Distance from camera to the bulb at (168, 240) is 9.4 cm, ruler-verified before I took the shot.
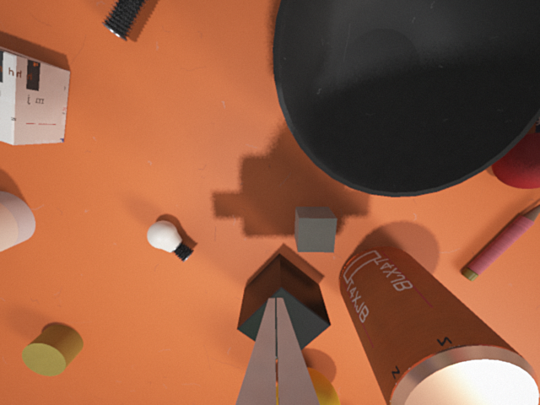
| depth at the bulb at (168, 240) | 9.4 cm. |
